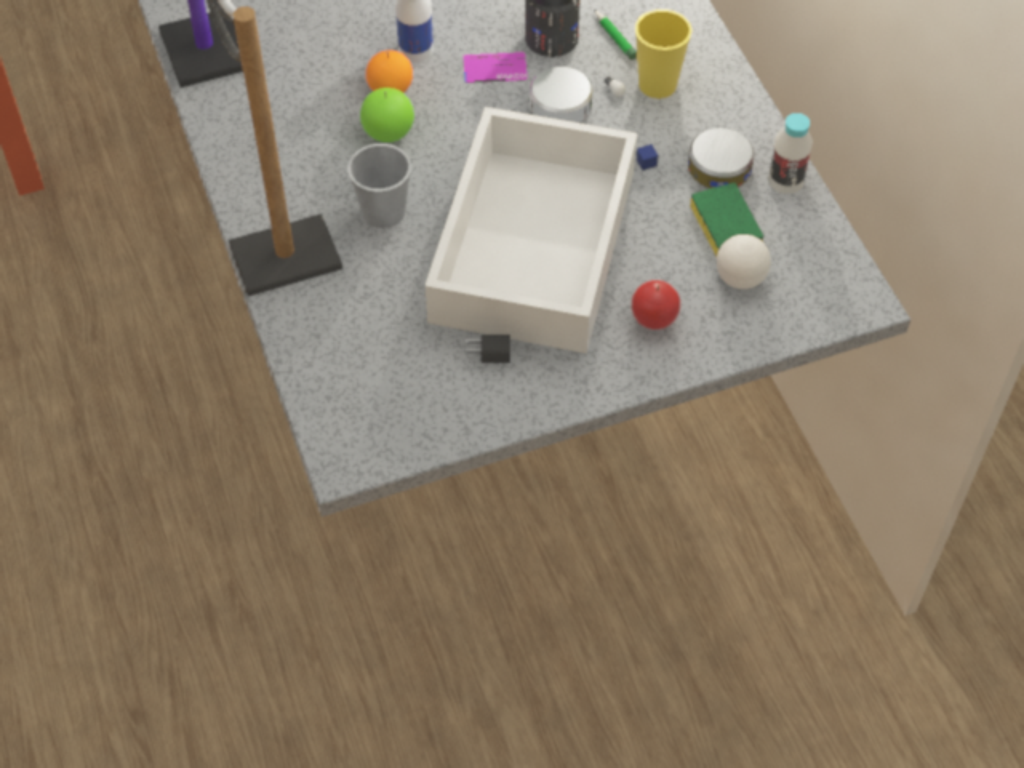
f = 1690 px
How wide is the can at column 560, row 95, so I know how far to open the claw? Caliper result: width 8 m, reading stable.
8 m can't be right. It looks like about 8 cm.

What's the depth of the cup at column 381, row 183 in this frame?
218 cm

